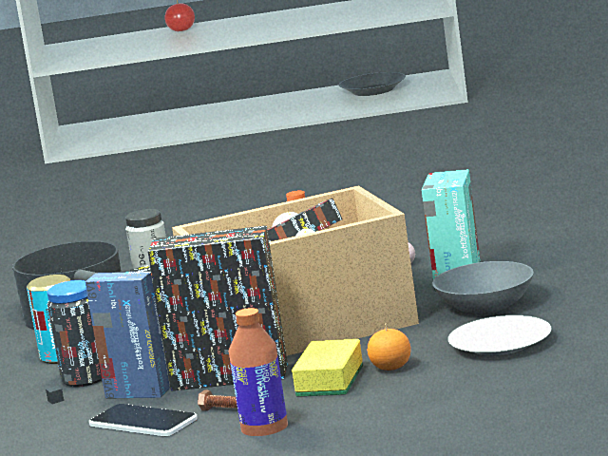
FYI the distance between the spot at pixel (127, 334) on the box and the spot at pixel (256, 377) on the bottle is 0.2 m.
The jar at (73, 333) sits 2.3 m from the camera.
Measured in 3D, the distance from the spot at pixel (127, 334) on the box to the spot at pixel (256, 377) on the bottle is 0.2 m.
